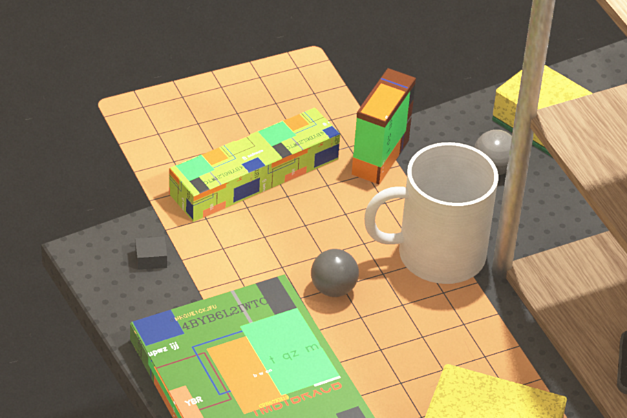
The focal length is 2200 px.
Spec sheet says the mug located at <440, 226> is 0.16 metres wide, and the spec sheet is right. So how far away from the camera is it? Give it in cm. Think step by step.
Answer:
Real span ~ 16.0 cm (given)
Edges: (402, 261), (490, 159)
Span in the image = sqrt((490 - 402)**2 + (261 - 159)**2) = 135 px
Depth = focal length * real span / span in the image = 2200 * 16.0 / 135 = 260.7 cm
